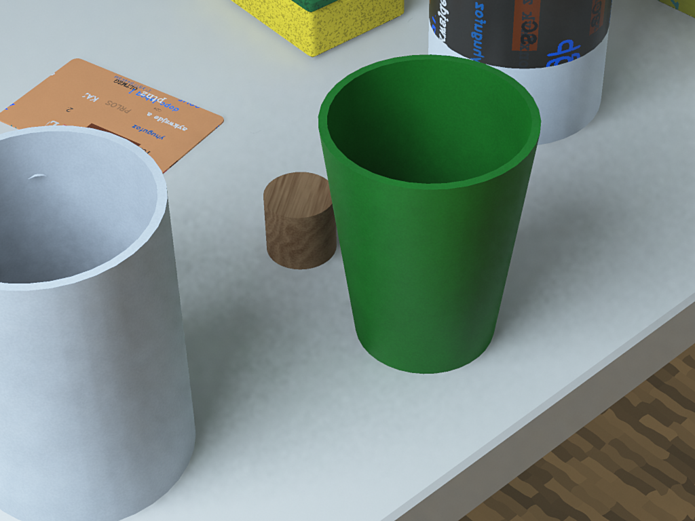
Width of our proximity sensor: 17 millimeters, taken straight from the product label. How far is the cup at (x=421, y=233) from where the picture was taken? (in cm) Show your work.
True size ≈ 6.6 cm
Endpoints: (330, 190), (516, 233)
Apparent size = √((516 - 330)² + (233 - 190)²) = 191 px
Focal length ≈ 1620 px
Depth = focal length × true size / apparent size = 1620 × 6.6 / 191 = 56.0 cm
